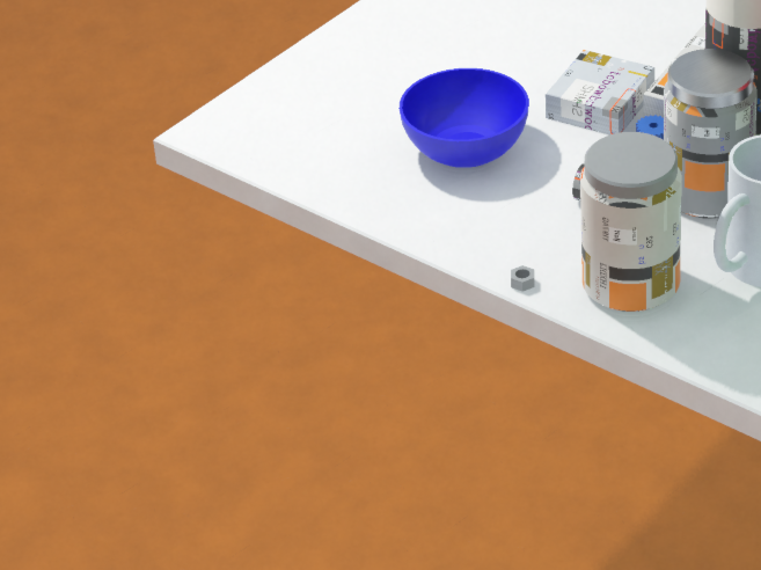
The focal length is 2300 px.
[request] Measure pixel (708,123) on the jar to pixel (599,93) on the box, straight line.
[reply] 0.2 m.
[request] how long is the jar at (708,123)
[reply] 0.14 m.
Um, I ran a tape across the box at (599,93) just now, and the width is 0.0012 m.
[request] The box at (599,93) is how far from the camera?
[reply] 2.08 m.
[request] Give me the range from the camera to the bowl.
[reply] 2.08 m.
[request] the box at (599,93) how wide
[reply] That 0.0012 m doesn't fit this picture. I'd estimate 0.08 m.
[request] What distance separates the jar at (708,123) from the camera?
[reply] 1.91 m.
